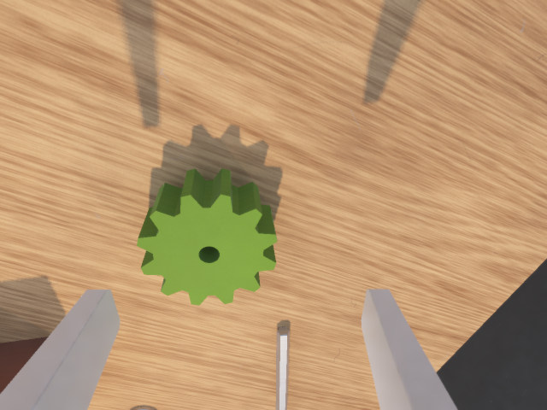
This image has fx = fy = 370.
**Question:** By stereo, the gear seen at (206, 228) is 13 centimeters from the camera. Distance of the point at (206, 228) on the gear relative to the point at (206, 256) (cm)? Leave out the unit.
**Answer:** 1.6

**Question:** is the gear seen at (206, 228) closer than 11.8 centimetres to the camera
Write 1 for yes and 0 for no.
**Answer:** 0

